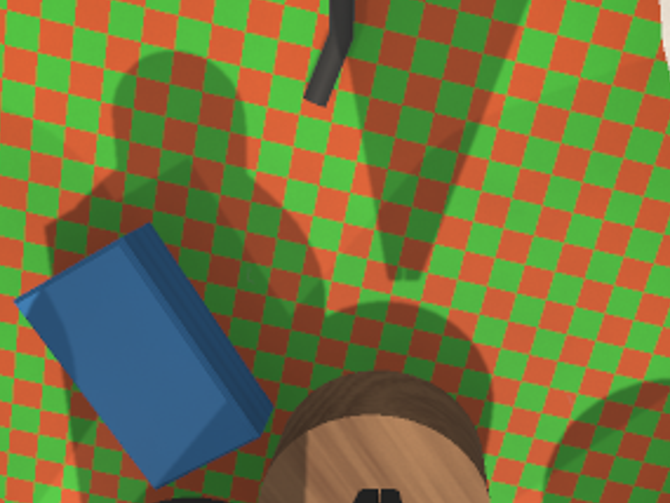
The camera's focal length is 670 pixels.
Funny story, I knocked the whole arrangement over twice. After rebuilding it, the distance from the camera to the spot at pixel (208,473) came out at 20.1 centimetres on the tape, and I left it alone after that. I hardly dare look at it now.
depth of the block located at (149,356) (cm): 17.2
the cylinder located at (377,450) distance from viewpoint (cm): 16.3
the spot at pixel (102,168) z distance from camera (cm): 18.1
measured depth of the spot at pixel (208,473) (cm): 20.1
